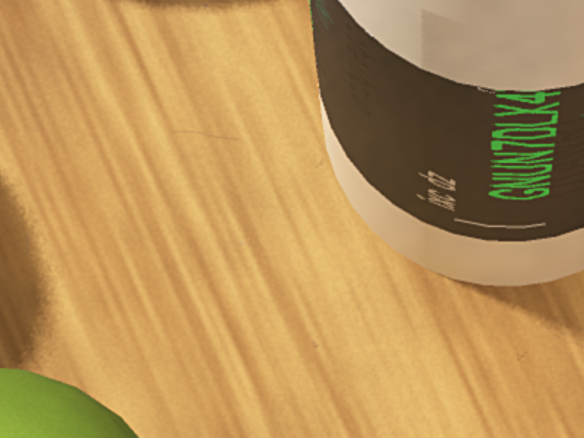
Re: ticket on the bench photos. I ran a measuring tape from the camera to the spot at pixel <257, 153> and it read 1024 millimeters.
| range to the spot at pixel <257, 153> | 1024 millimeters |
